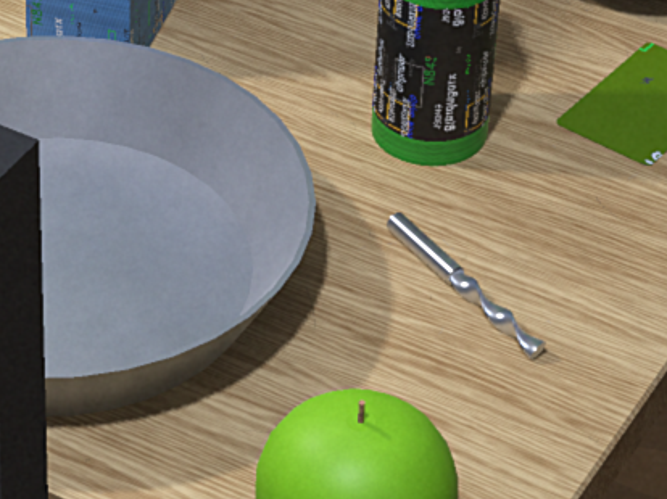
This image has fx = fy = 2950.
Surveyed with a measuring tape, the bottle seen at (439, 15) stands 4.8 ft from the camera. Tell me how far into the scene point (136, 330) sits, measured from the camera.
~4.6 ft

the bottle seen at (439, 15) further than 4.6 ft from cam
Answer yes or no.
yes

